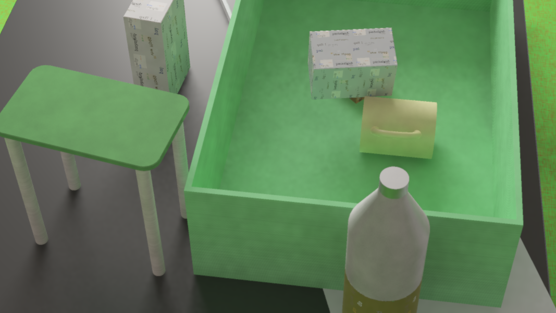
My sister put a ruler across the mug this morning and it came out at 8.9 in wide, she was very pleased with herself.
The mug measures 8.9 in across.
